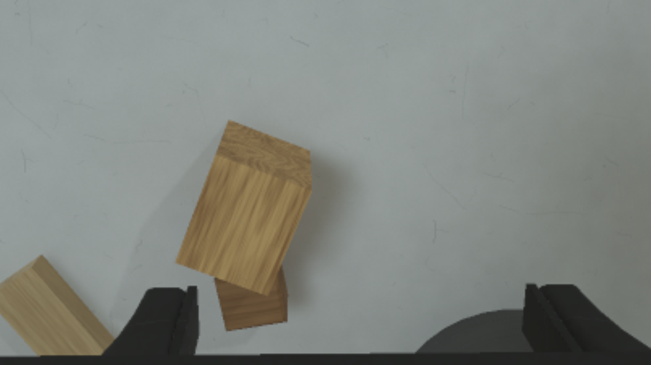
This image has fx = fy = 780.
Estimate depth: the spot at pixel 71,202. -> Around 340 millimetres
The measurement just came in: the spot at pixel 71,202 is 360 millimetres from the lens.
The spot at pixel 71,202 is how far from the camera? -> 360 millimetres
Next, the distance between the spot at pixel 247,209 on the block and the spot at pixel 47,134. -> Around 113 millimetres
